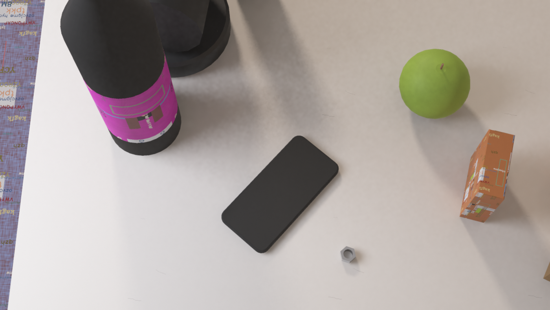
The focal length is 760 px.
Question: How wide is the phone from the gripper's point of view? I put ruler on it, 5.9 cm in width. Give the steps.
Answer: Actual size = 5.9 cm (from the question)
No estimate is needed, so the answer is 5.9 cm.
